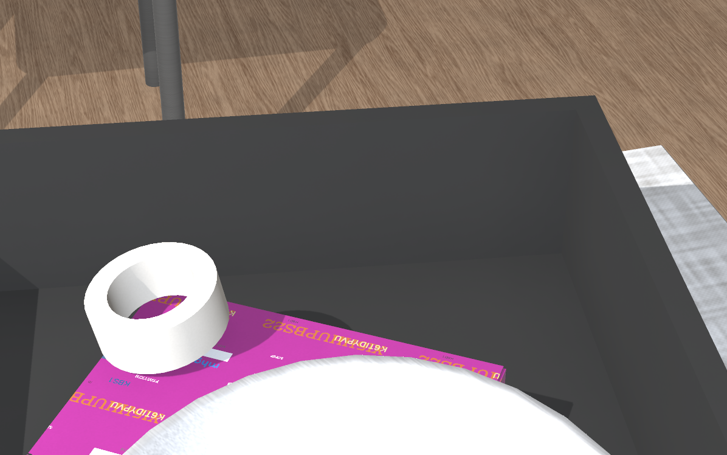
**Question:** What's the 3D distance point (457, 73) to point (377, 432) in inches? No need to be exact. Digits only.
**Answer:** 73

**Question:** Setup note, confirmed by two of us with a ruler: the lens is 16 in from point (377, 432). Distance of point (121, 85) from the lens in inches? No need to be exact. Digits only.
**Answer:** 85

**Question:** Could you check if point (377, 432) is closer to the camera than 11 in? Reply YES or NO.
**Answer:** NO

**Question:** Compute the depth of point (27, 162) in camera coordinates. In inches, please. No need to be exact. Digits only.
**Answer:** 22

